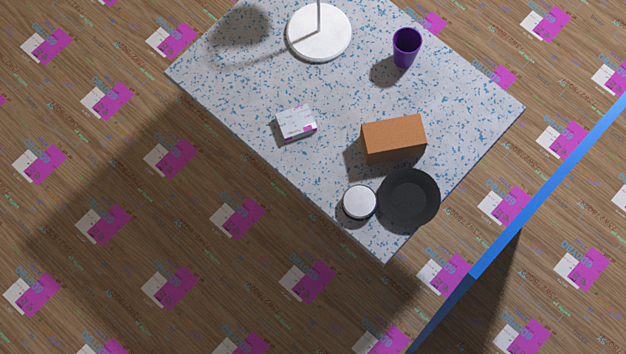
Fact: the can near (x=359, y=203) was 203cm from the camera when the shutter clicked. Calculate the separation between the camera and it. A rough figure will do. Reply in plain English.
The depth is 203cm.
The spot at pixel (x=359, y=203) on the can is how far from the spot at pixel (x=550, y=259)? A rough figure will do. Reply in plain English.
It comes to 100cm.
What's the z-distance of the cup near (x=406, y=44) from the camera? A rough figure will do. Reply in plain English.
The depth is 216cm.
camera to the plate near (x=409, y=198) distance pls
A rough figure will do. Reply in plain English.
It's 207cm away.
